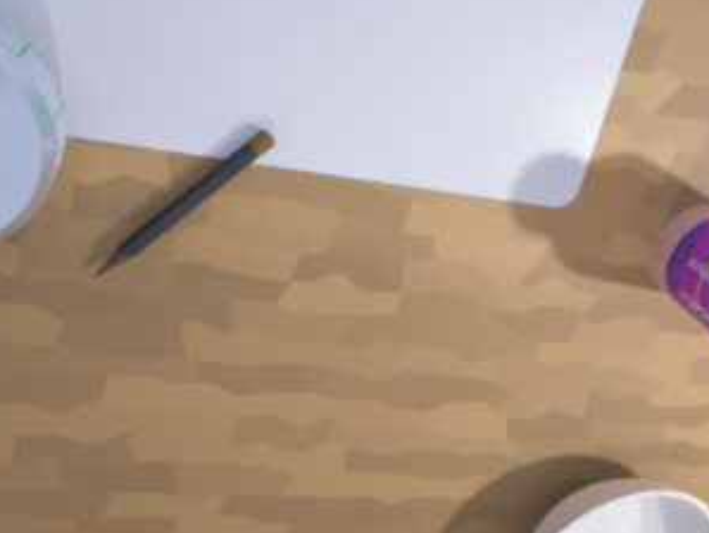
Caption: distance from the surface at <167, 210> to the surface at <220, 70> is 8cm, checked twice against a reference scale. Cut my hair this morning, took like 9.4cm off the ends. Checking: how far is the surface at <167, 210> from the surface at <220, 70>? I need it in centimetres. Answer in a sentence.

The distance from the surface at <167, 210> to the surface at <220, 70> is 8cm.

